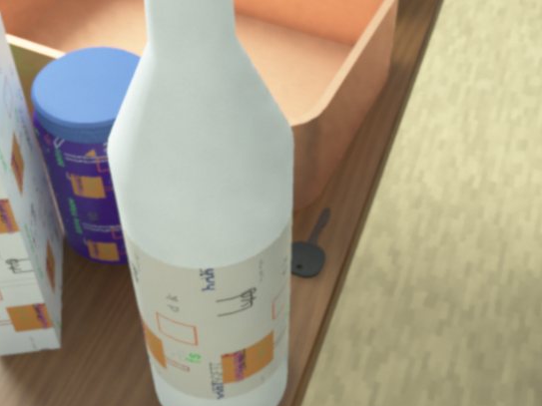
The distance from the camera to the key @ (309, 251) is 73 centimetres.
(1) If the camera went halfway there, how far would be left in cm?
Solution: 36.5
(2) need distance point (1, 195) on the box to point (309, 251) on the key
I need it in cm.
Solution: 29
